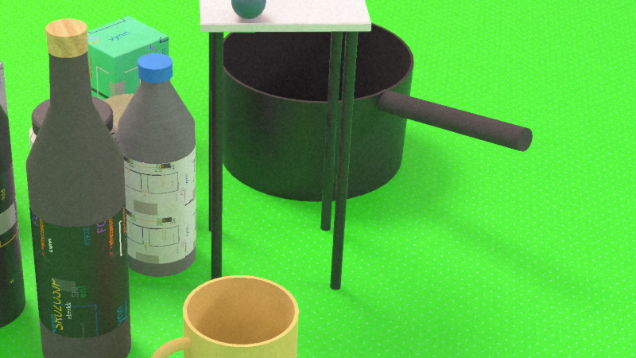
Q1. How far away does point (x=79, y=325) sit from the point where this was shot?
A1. 107.2 centimeters

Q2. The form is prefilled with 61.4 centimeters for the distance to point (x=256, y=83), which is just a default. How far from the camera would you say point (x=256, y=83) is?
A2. 145.8 centimeters

